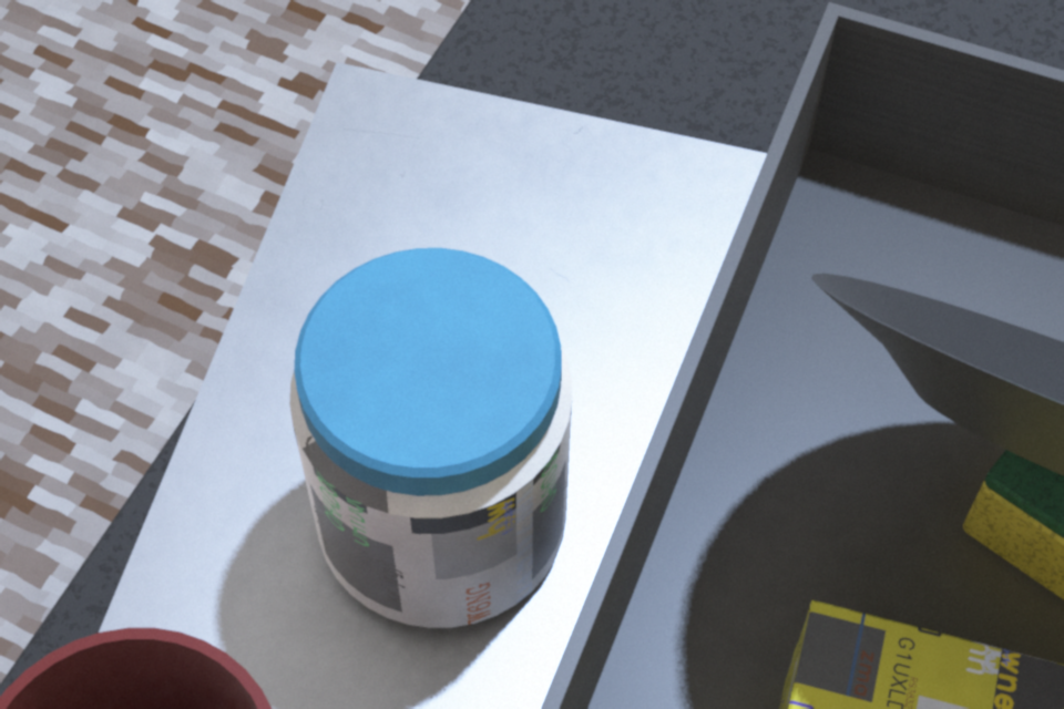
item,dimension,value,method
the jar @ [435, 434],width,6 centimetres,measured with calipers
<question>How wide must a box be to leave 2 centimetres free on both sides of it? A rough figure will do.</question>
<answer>10 centimetres</answer>
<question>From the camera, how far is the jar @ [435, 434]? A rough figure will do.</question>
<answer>Around 38 centimetres</answer>
